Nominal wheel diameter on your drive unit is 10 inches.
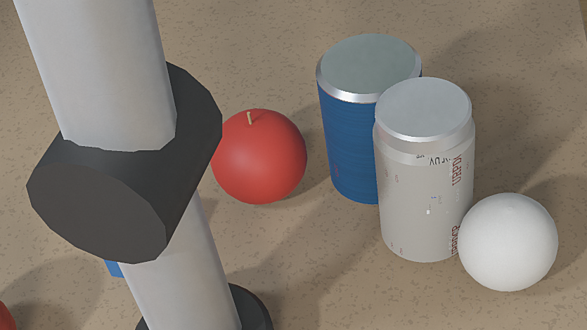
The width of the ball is 2.5 inches.
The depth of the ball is 21.5 inches.
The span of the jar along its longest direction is 5.1 inches.
